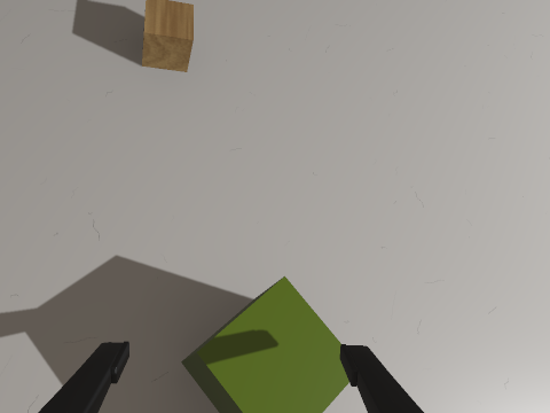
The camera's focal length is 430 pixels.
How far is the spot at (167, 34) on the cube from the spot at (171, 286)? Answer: approx 12.3 centimetres
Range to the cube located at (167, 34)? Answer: Maybe 21.3 centimetres.
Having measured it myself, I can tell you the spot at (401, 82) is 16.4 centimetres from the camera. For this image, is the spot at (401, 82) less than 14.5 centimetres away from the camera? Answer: no
